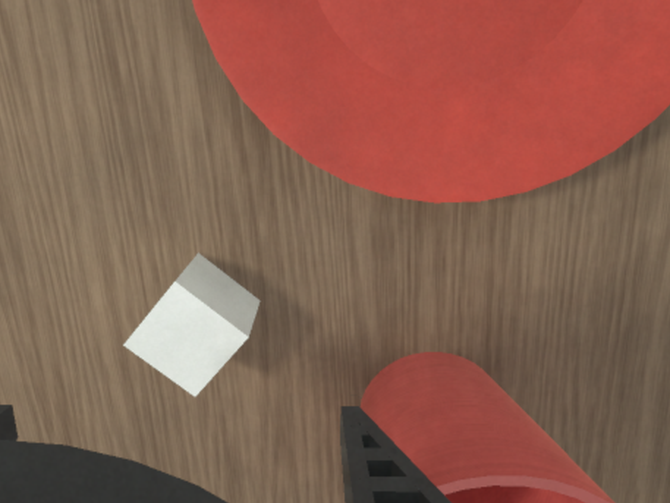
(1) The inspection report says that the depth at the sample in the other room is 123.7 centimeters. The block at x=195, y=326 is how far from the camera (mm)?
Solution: 164
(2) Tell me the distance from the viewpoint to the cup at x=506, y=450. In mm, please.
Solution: 132
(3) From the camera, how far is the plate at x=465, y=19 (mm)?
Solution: 163
